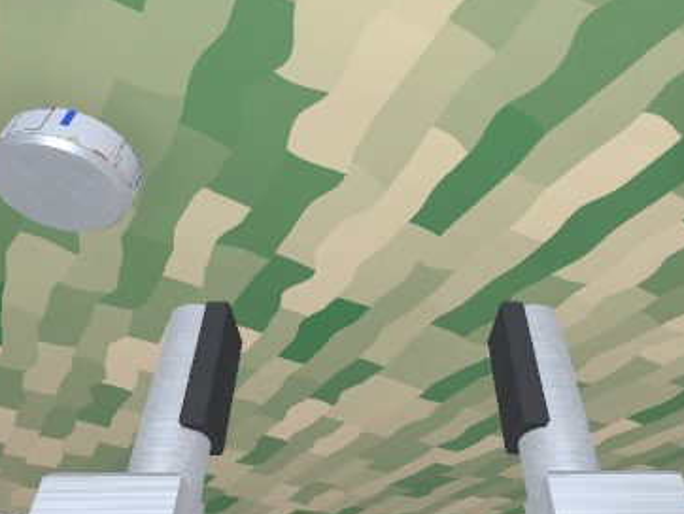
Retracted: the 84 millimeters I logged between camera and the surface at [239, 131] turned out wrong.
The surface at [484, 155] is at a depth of 354 millimeters.
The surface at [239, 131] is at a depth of 349 millimeters.
